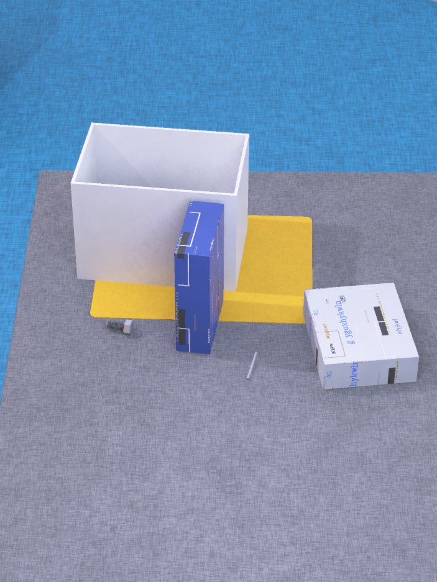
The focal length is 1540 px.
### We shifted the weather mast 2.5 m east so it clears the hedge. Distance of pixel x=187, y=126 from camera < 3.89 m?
No

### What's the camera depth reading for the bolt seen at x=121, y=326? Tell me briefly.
2.76 m.

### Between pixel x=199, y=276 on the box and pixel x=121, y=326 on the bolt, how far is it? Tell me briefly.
Around 0.22 m.

